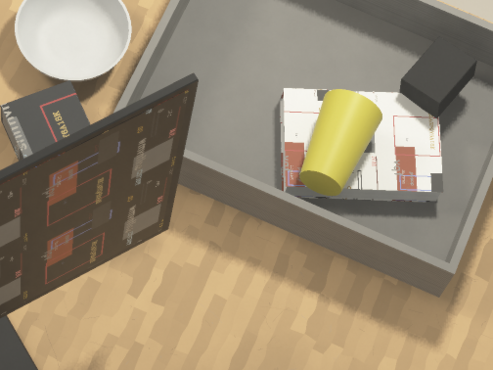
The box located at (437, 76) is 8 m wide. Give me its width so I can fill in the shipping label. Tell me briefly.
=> 8 m can't be right. It looks like about 8 cm.
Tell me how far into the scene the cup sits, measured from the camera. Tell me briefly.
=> I'd say 185 cm.
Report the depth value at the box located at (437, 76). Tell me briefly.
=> Around 193 cm.
